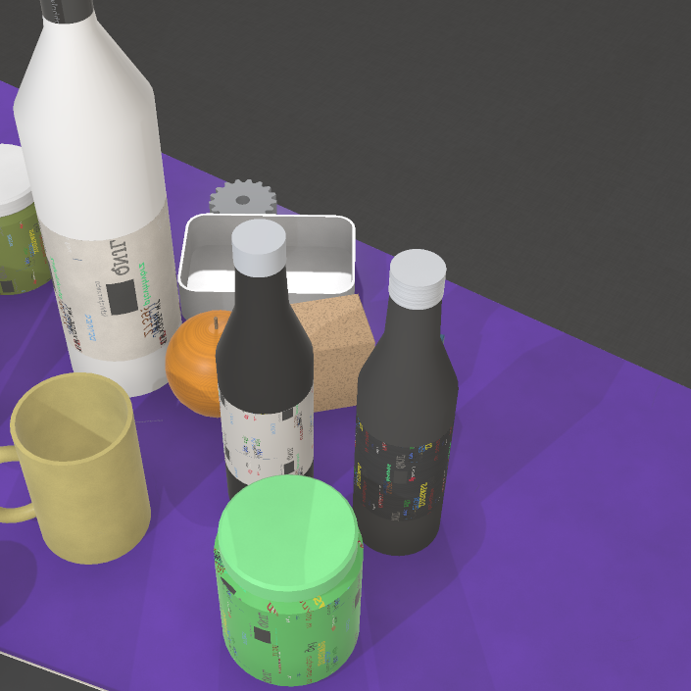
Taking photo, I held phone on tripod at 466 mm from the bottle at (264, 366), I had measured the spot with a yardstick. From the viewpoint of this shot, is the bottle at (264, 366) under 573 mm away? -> Yes
